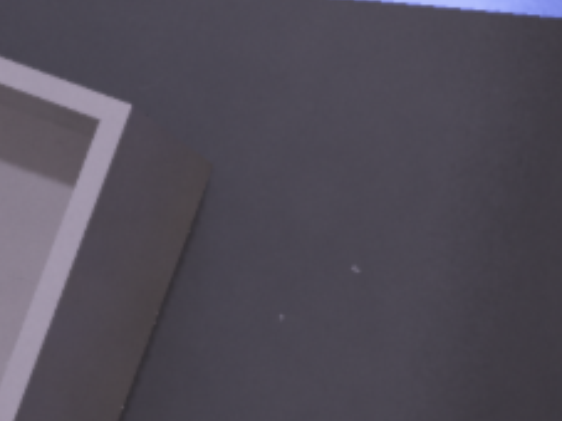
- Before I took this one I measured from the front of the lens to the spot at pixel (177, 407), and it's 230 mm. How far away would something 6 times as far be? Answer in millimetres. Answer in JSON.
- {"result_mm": 1380}
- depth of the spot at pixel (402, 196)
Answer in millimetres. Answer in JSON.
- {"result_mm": 227}
